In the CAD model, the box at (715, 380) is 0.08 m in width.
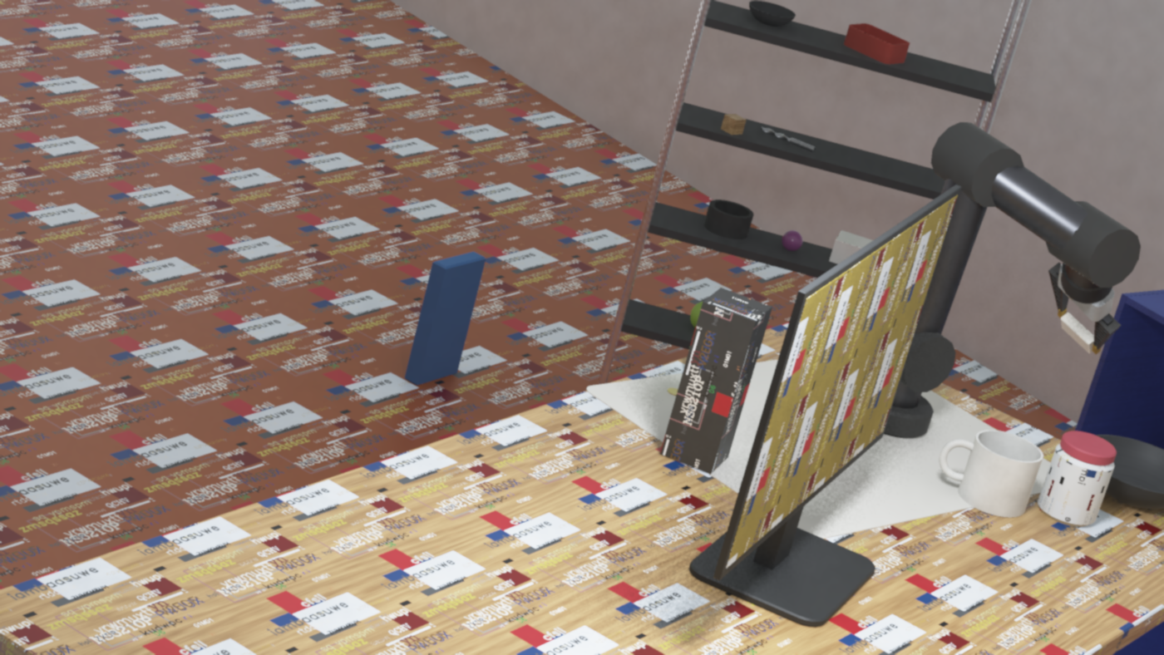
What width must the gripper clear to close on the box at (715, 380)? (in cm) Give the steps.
Real size ≈ 8.0 cm (given)
Answer: 8.0 cm
